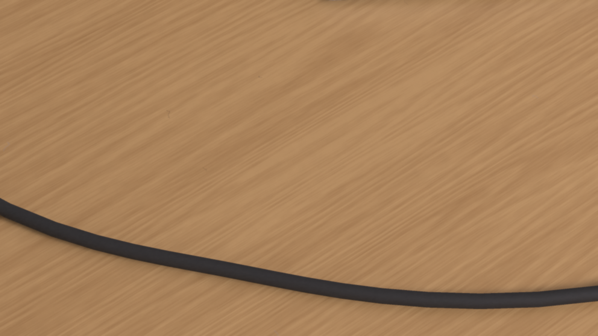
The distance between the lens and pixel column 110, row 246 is 21.4in.
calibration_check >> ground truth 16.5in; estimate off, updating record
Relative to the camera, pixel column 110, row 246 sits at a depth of 16.5in.
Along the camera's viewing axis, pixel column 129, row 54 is 18.3in out.
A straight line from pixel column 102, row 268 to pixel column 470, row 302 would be 3.4in long.
